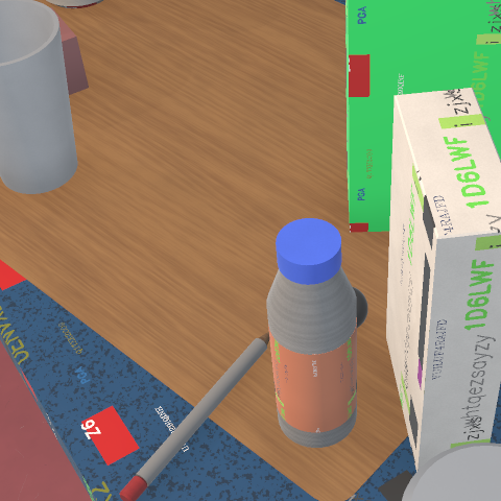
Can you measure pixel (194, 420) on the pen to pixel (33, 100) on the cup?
The segment joining pixel (194, 420) on the pen and pixel (33, 100) on the cup has a length of 0.231 metres.
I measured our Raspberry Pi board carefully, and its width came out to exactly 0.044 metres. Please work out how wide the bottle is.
The span of the bottle from edge to edge is 0.042 metres.
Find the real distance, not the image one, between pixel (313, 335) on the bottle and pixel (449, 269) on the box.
Taking depth into account, pixel (313, 335) on the bottle and pixel (449, 269) on the box are 0.088 metres apart.
